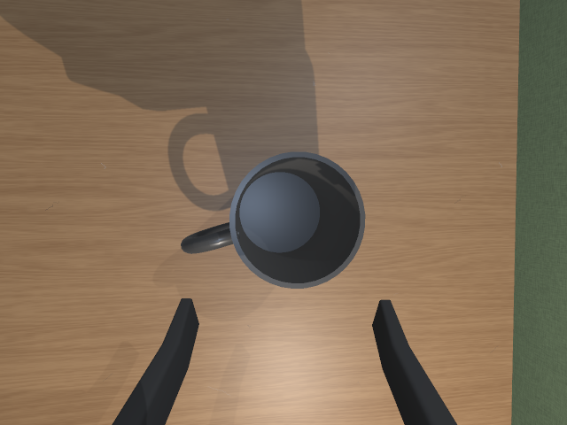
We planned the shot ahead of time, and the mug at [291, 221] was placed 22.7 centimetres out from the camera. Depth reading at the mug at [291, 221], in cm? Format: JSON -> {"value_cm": 22.7}
